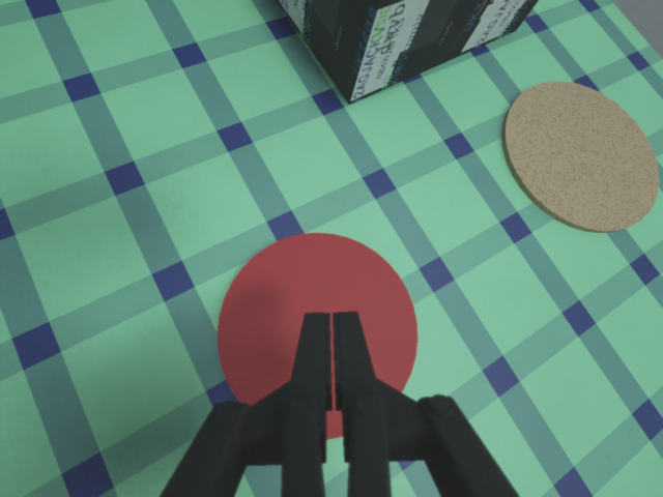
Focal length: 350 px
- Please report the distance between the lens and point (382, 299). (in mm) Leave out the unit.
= 167
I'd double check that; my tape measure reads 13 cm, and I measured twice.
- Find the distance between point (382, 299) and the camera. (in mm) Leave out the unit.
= 130
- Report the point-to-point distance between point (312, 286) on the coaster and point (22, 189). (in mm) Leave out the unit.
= 110
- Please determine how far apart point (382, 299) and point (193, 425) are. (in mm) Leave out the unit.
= 76
